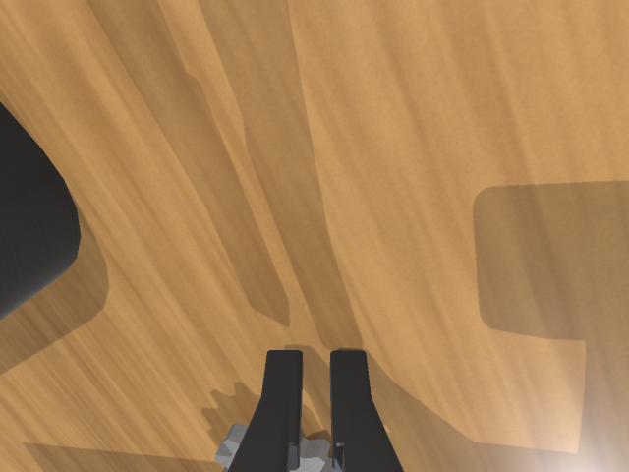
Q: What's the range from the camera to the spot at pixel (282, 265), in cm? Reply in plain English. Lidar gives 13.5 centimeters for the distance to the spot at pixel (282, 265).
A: 13.5 cm from the camera.
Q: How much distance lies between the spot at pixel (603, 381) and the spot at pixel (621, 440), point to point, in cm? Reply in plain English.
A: I get 2.4 cm.
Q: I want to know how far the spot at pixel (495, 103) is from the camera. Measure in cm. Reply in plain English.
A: That's 9.8 cm.
